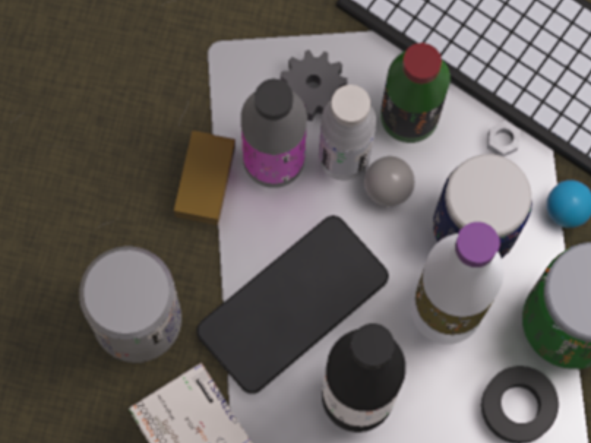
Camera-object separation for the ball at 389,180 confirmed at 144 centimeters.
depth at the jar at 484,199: 137 centimeters.
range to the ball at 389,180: 144 centimeters.
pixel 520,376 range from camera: 142 centimeters.
